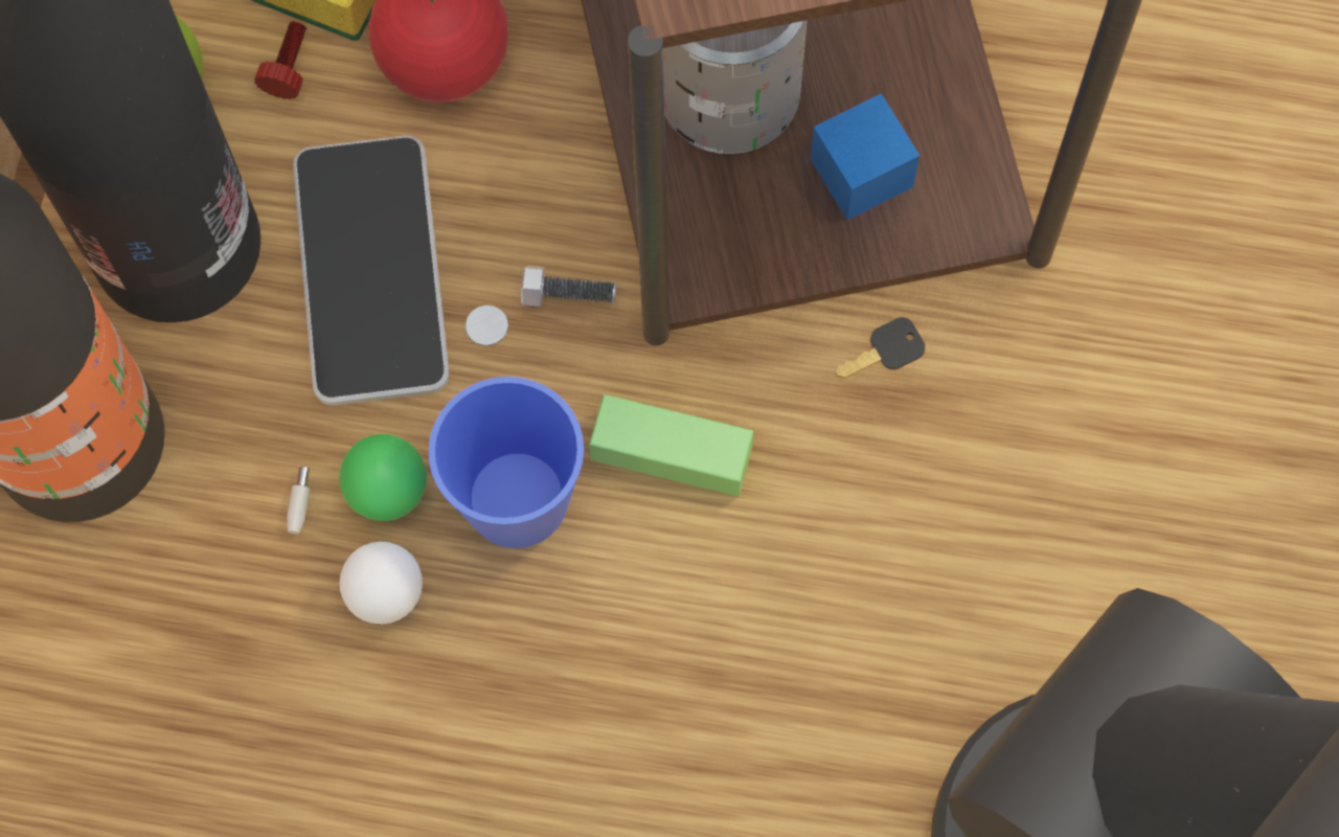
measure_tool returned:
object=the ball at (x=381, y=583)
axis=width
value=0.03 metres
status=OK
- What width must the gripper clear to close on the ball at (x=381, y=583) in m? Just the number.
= 0.03
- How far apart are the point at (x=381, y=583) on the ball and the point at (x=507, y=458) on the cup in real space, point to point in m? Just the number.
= 0.08
